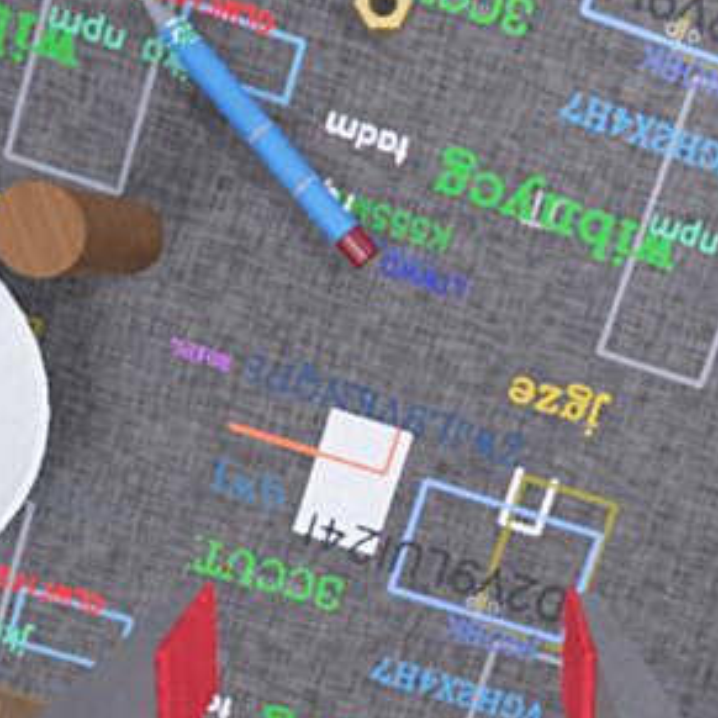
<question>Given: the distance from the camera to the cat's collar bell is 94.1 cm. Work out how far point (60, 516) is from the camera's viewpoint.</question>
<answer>37.3 cm</answer>
